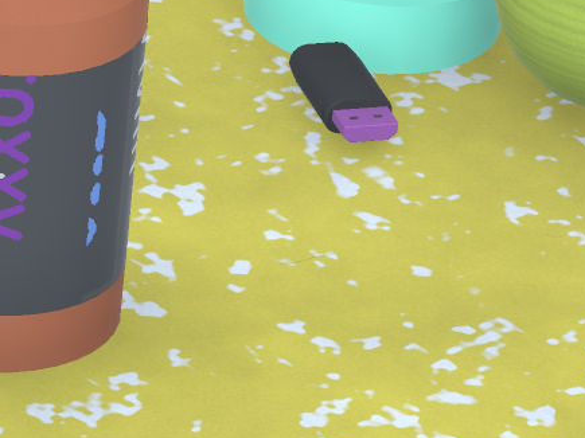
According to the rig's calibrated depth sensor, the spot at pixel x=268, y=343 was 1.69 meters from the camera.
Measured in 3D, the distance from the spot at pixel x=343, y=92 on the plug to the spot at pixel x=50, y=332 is 0.15 meters.
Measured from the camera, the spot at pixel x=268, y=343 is 1.69 meters away.
